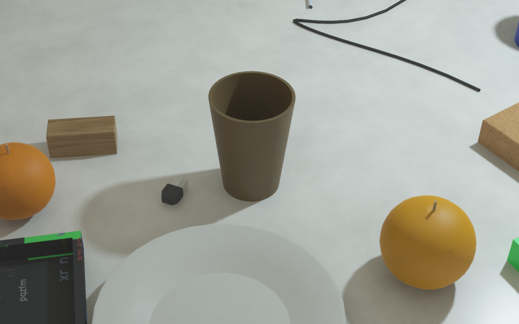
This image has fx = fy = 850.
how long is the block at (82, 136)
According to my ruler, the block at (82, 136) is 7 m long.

It looks closer to 7 cm, so I'd double-check that 7 m.

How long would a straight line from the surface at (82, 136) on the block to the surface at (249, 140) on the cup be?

about 19.5 cm

